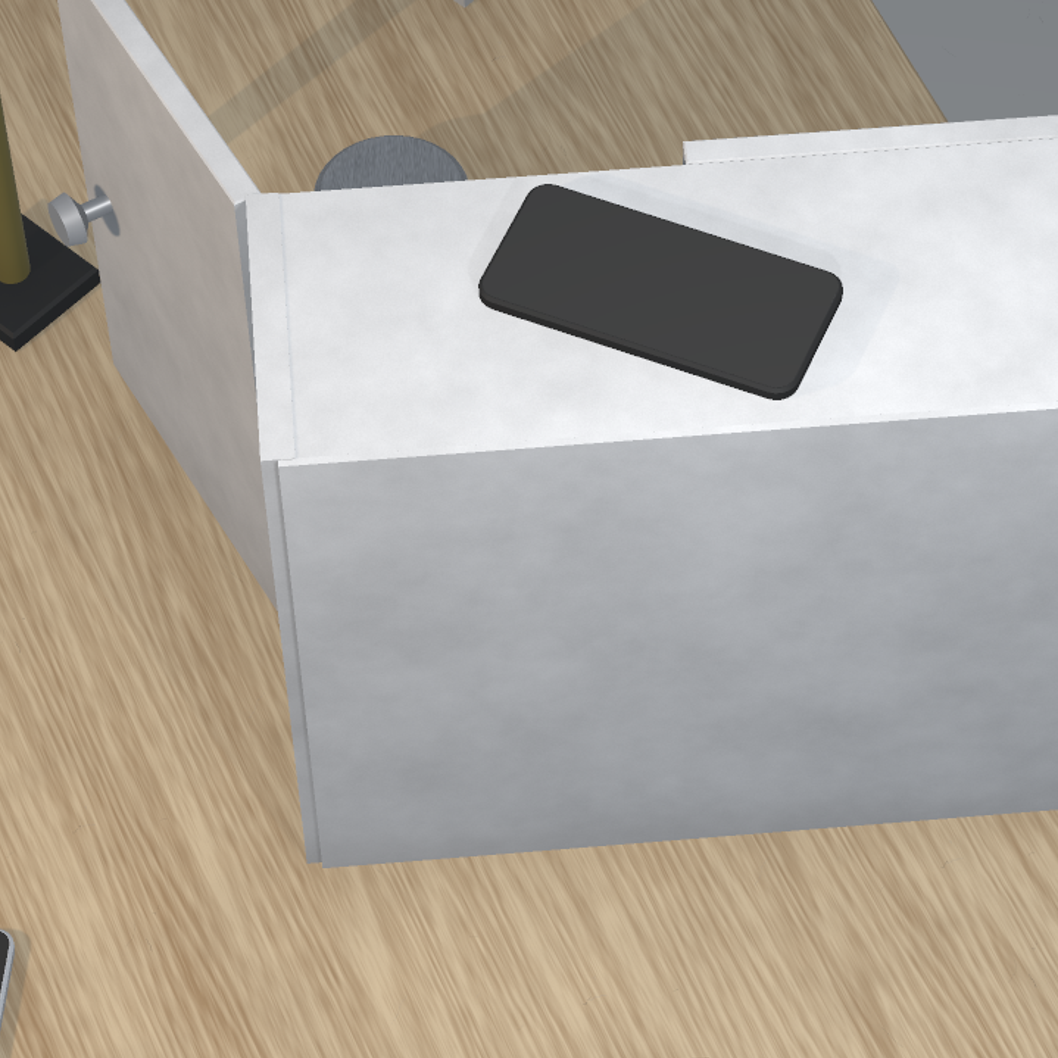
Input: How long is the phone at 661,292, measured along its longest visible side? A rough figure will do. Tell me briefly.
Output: 15 centimeters or so.
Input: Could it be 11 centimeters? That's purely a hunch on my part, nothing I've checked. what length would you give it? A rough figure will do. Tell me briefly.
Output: Maybe 15 centimeters.
